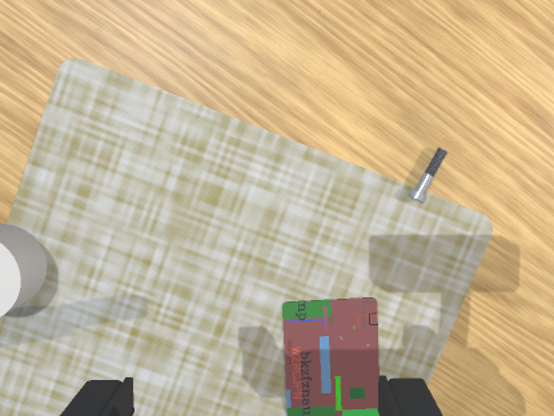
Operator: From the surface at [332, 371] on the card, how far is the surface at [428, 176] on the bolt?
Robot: 12.3 cm
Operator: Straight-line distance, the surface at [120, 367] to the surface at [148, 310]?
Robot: 3.8 cm
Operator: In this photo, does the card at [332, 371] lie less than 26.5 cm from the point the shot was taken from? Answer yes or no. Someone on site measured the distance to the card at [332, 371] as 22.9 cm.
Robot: yes
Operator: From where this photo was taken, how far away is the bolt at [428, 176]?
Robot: 20.5 cm
